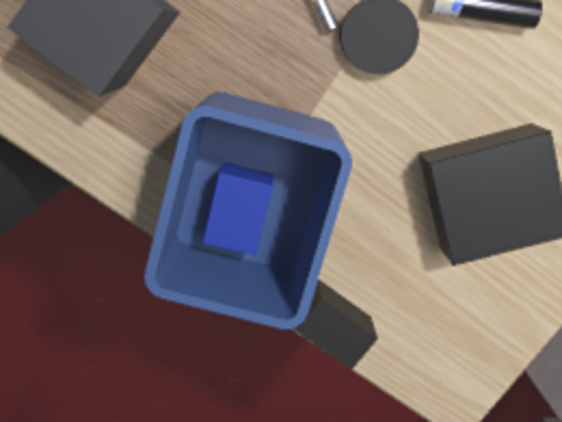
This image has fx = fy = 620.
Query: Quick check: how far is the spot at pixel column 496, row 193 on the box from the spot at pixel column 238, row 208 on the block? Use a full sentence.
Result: The vector from the spot at pixel column 496, row 193 on the box to the spot at pixel column 238, row 208 on the block has a length of 15.5 centimetres.
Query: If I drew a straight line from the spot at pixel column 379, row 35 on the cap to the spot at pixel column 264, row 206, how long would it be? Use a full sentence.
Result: The vector from the spot at pixel column 379, row 35 on the cap to the spot at pixel column 264, row 206 has a length of 12.4 centimetres.
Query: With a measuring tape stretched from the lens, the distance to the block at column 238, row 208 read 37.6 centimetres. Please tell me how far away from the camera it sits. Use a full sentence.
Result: The scene depth at the block at column 238, row 208 is 37.6 centimetres.
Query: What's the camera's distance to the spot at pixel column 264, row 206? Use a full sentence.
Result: Seen from the camera, the spot at pixel column 264, row 206 lies at a depth of 37.6 centimetres.
